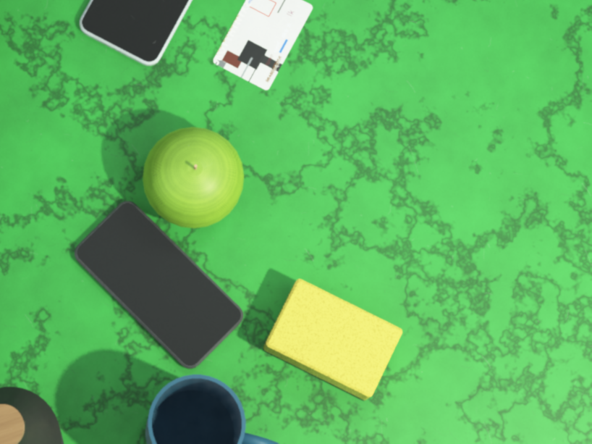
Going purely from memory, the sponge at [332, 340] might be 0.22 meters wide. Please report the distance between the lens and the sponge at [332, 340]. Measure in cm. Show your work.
Physical span ≈ 6.6 cm
Edge pixels: (314, 376), (350, 304)
Span in pixels = √((350 - 314)² + (376 - 304)²) = 80 px
Focal length ≈ 2110 px
Distance = focal length × physical span / span in pixels = 2110 × 6.6 / 80 = 174.1 cm
